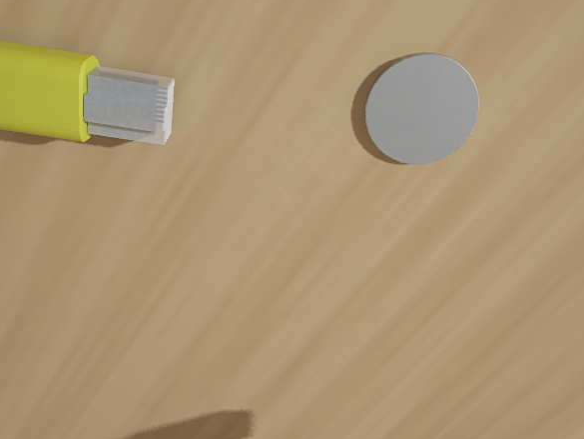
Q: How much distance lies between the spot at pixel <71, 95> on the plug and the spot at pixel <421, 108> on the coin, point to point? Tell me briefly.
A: Looks like 6.8 centimetres.
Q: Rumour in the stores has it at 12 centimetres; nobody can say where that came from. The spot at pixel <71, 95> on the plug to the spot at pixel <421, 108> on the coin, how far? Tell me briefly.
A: My estimate is 6.8 centimetres.
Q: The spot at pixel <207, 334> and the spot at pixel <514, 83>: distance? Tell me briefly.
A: Straight line: 9.3 centimetres.
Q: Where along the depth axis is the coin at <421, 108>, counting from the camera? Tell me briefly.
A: 11.6 centimetres, roughly.
